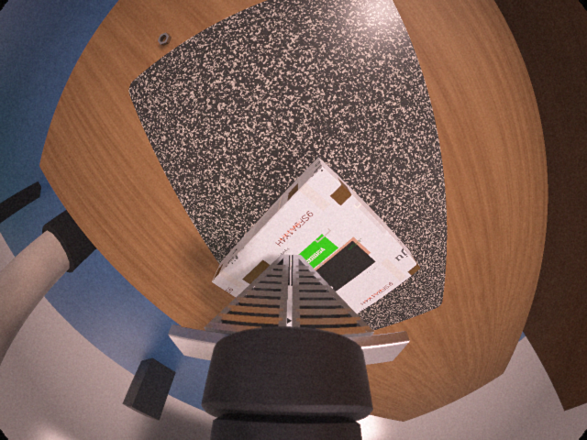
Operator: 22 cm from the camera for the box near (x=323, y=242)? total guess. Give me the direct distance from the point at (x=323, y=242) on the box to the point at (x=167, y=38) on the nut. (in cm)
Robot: Roughly 20.4 cm.
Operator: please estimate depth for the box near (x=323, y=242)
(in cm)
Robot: Roughly 16.3 cm.
